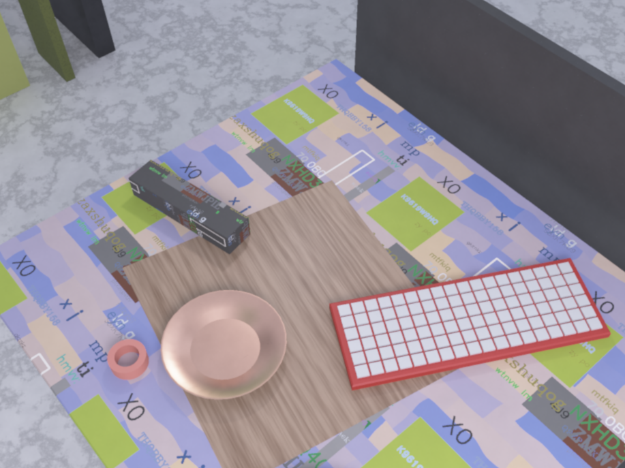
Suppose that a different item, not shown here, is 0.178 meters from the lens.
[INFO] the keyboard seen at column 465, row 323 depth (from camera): 0.968 meters
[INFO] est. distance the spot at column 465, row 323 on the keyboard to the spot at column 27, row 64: 2.242 meters
